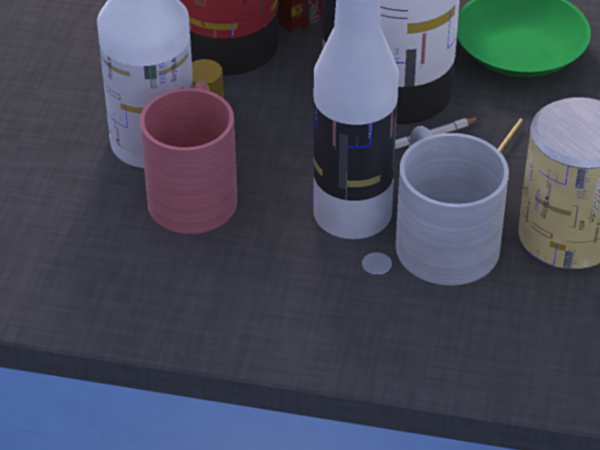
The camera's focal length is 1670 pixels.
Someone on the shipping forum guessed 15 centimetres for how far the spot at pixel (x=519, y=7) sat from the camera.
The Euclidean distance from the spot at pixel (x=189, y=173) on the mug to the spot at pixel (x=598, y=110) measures 29.8 centimetres.
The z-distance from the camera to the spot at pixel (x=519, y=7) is 143.8 centimetres.
